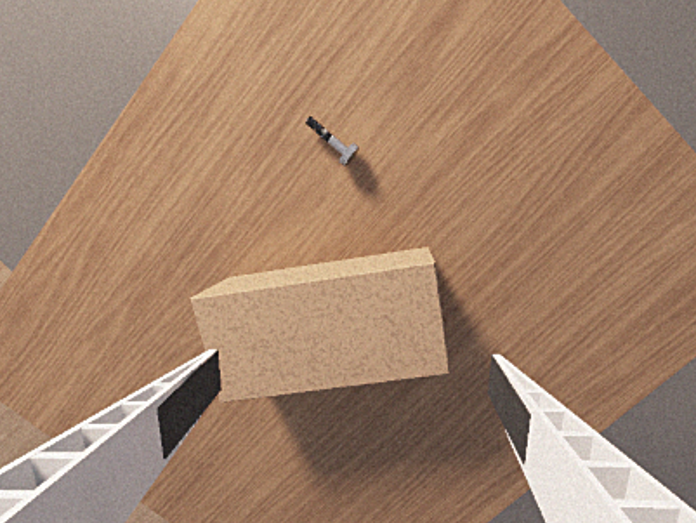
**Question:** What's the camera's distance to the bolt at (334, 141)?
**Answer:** 0.203 meters

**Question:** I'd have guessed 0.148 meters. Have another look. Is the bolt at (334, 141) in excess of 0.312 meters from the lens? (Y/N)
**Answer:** N

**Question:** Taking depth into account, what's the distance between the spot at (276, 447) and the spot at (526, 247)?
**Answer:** 0.227 meters

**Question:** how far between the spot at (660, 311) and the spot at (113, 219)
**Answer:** 0.359 meters

